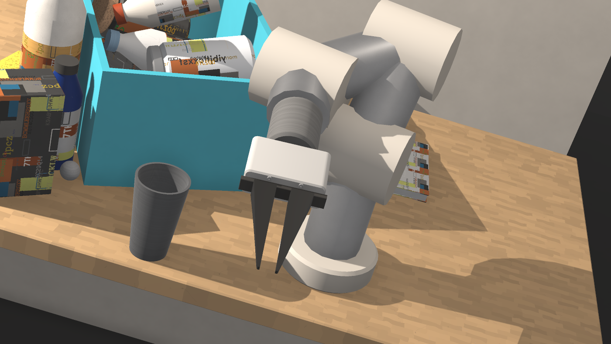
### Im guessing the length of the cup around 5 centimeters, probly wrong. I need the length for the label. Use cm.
Approx. 12 centimeters.

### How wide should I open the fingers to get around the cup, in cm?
Approx. 6 centimeters.

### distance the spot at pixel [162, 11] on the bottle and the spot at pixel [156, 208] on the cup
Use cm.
Approx. 38 centimeters.

